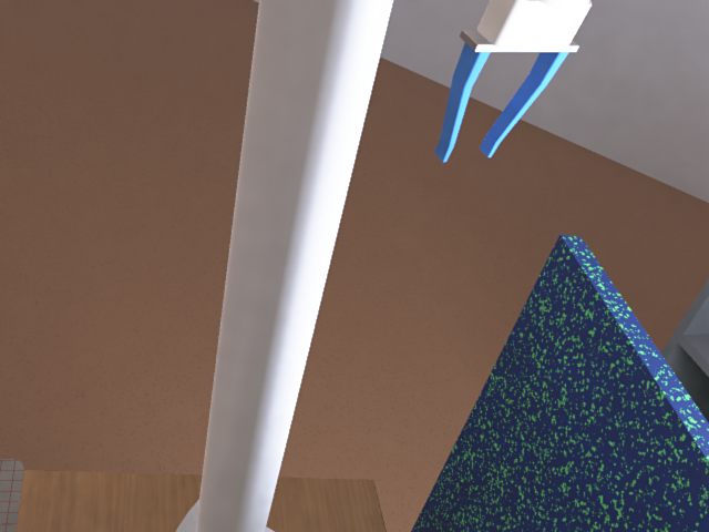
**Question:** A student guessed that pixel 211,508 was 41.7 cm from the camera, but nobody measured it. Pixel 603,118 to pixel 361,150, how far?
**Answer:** 111.1 cm.

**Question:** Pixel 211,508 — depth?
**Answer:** 49.4 cm.

